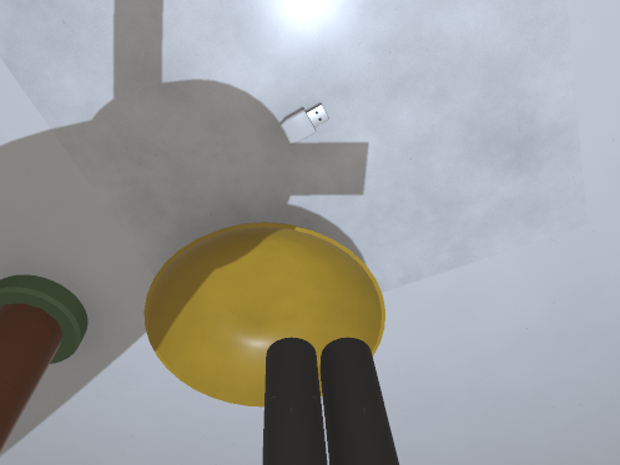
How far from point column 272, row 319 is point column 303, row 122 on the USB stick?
about 0.185 metres
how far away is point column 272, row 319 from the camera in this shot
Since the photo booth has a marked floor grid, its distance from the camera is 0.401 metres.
0.401 metres
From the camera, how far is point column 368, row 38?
about 0.29 metres
